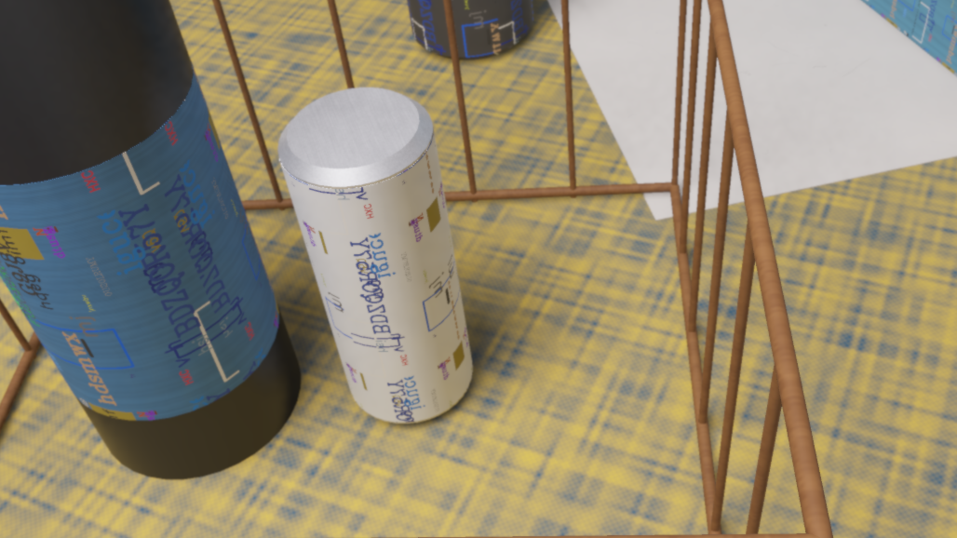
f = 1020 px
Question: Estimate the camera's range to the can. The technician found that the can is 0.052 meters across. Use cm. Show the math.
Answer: True span ≈ 5.2 cm (as stated)
Edges: (316, 276), (450, 234)
Span in the image = sqrt((450 - 316)^2 + (276 - 234)^2) = 140 px
Distance = focal length * true span / span in the image = 1020 * 5.2 / 140 = 37.9 cm
